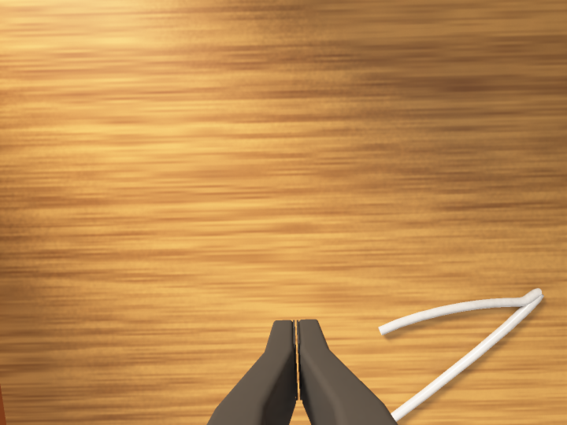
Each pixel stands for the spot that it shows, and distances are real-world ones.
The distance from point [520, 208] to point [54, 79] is 35.9 cm.
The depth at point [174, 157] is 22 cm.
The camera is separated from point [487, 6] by 20.7 cm.
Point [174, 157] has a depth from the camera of 22 cm.
